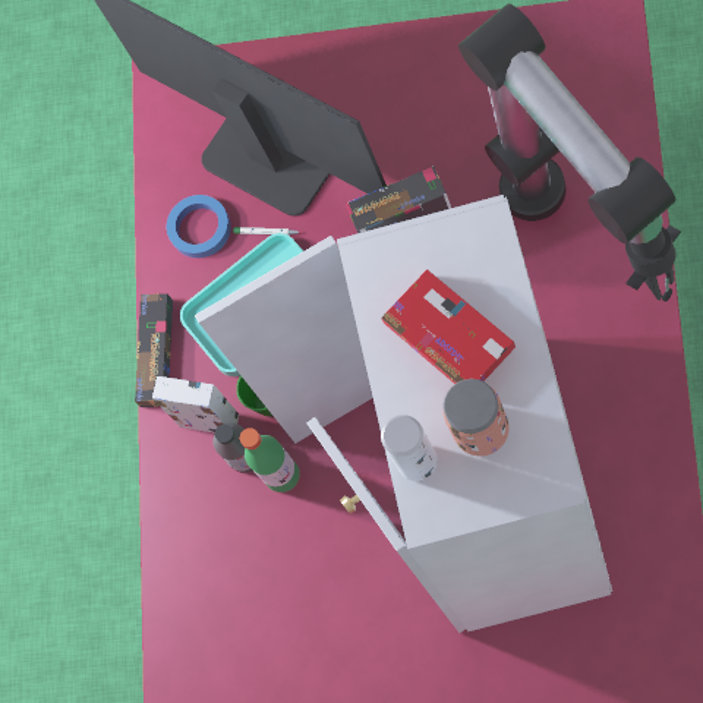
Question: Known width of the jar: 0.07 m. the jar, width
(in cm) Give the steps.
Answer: Physical size ≈ 7.0 cm, as given
There's nothing to calculate: the width is 7.0 cm.
